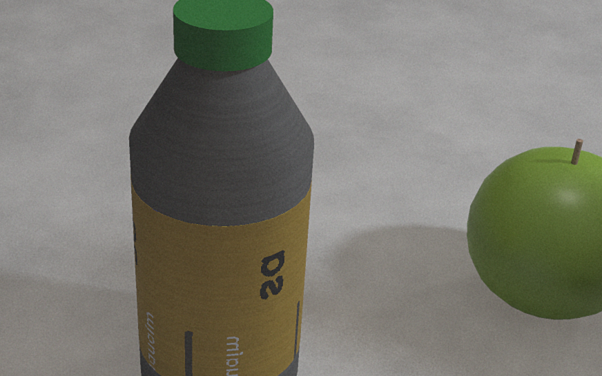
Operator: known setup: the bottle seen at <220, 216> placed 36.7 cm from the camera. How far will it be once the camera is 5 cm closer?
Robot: 31.7 cm.
